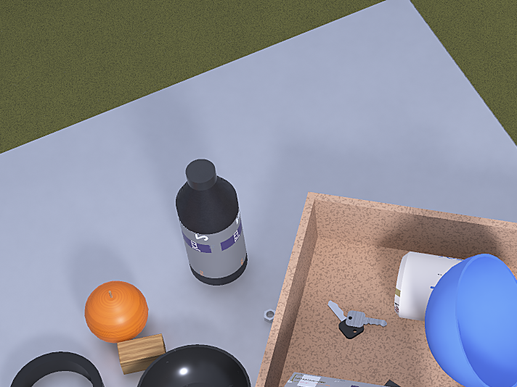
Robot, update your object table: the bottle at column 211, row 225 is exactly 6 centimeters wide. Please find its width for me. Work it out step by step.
Actual size = 6.0 cm (from the question)
There's nothing to calculate: the width is 6.0 cm.
